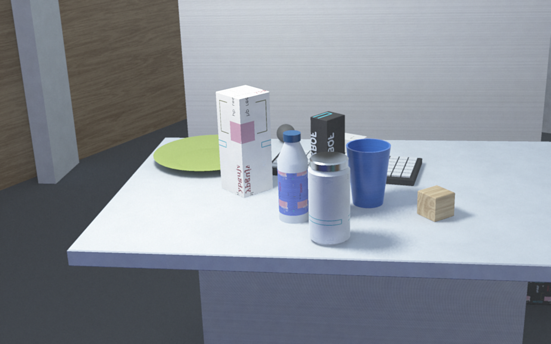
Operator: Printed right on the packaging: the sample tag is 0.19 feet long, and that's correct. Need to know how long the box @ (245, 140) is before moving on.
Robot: The overall length of the box @ (245, 140) works out to 0.7 feet.
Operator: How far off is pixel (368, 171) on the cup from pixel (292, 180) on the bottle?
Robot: The 3D distance between pixel (292, 180) on the bottle and pixel (368, 171) on the cup comes to 0.5 feet.
